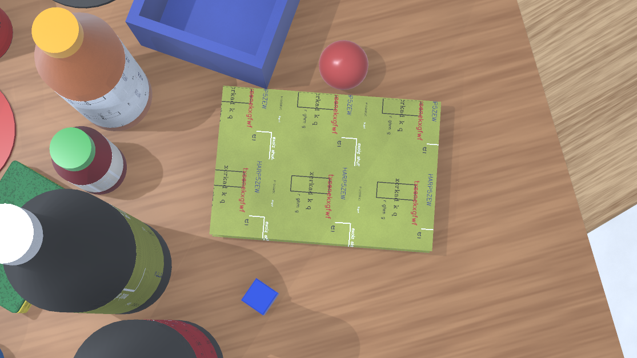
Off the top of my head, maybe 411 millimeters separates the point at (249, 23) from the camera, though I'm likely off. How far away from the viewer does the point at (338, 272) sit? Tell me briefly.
The point at (338, 272) sits 793 millimeters from the camera.
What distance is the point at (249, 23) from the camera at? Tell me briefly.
The camera sees the point at (249, 23) at a depth of 819 millimeters.
